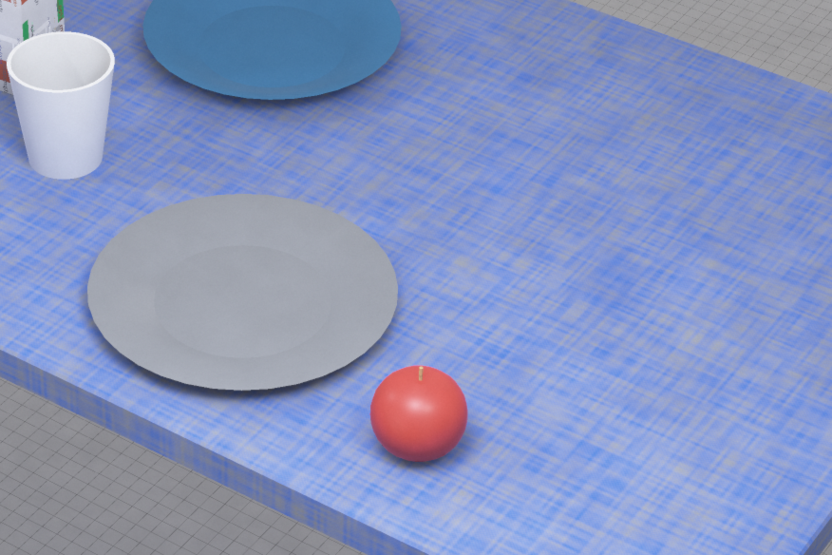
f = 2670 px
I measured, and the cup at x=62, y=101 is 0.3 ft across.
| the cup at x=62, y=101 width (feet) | 0.3 |
